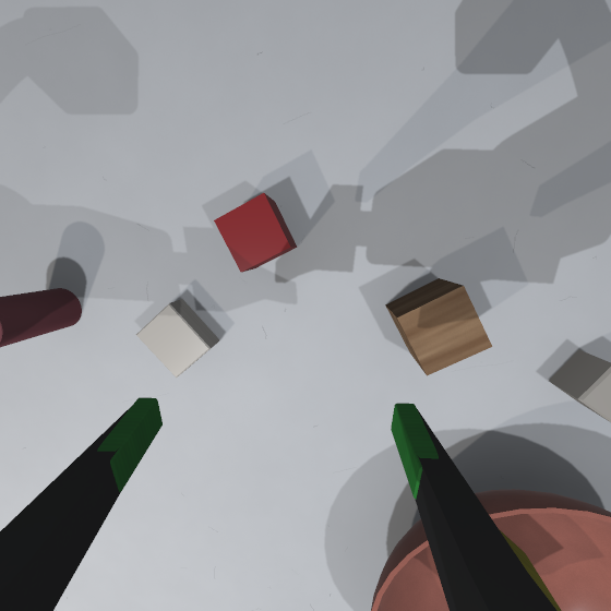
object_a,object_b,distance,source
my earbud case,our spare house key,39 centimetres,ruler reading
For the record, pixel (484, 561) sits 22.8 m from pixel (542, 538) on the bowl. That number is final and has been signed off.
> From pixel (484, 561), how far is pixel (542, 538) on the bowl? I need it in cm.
I think there's been a mix-up: it looks like 22.8 centimetres, not 22.8 m.
